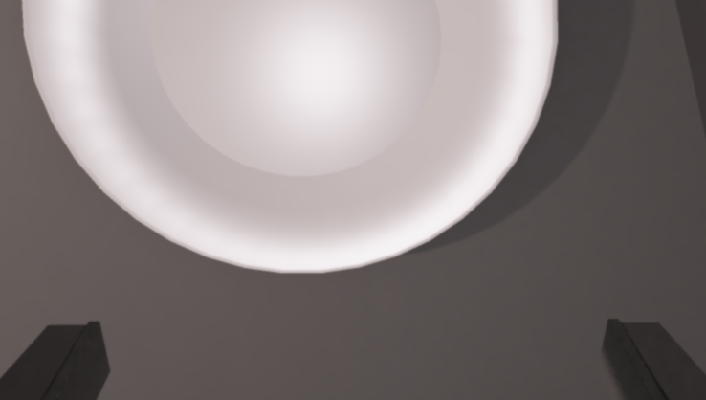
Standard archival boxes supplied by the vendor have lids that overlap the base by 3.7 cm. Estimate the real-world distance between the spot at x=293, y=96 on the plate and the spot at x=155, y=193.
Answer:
I'd say 9.7 cm.
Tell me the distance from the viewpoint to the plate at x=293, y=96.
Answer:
Looks like 36.3 cm.
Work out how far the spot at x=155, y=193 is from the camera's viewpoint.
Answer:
I'd say 37.6 cm.
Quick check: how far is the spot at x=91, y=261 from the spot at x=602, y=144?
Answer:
It's about 32.2 cm.
